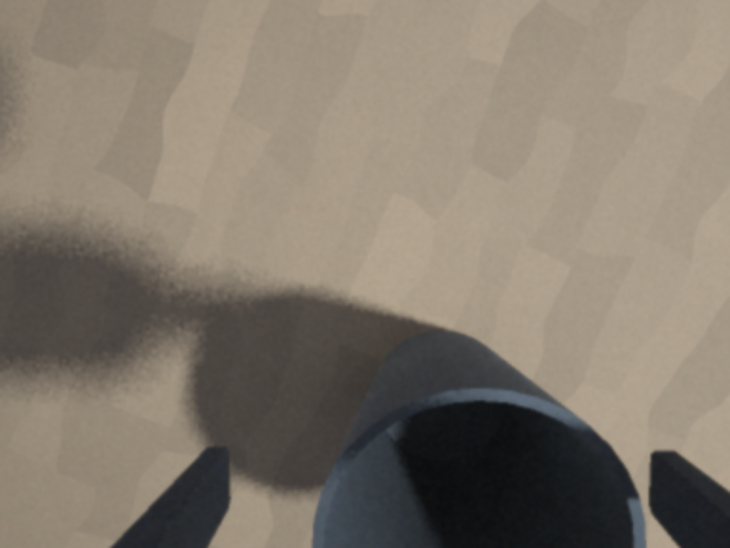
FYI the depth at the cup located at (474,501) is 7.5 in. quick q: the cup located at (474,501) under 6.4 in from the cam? No
